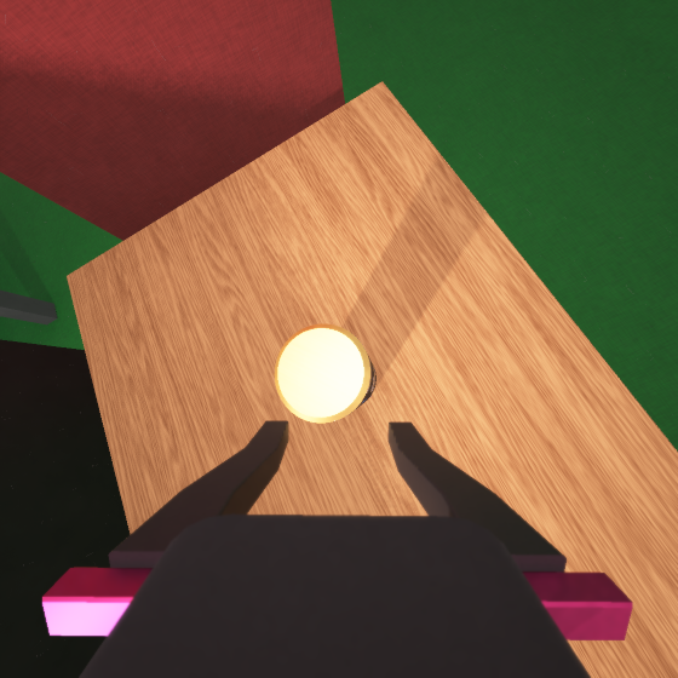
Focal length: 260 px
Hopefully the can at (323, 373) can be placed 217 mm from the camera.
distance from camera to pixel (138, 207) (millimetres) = 523
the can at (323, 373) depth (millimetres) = 168
